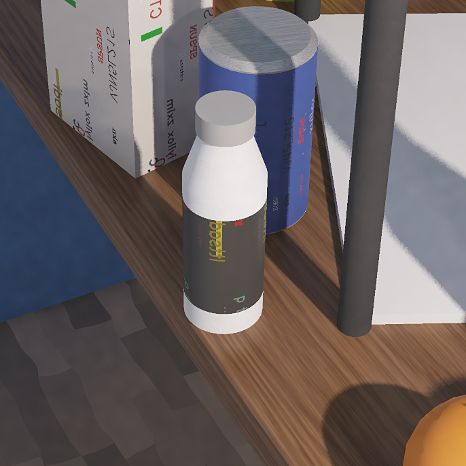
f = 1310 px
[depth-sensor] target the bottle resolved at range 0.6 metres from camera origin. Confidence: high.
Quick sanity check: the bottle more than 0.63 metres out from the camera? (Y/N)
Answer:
N
